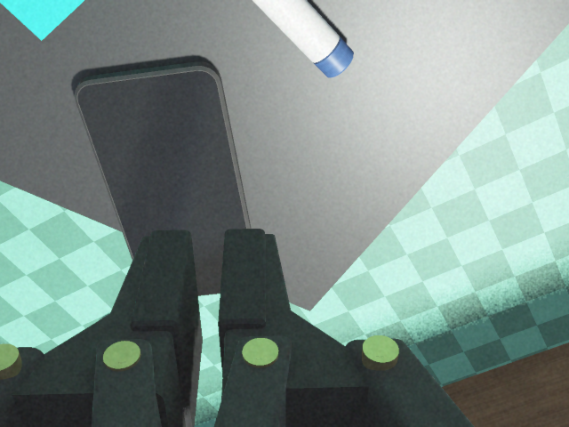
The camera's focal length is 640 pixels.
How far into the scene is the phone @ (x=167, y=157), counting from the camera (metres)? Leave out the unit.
0.341

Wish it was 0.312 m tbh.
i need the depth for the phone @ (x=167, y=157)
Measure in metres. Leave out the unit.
0.341

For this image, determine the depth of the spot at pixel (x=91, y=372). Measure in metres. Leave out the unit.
0.081

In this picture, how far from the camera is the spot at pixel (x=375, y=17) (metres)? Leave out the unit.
0.307

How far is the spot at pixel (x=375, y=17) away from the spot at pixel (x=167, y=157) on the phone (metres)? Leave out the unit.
0.128

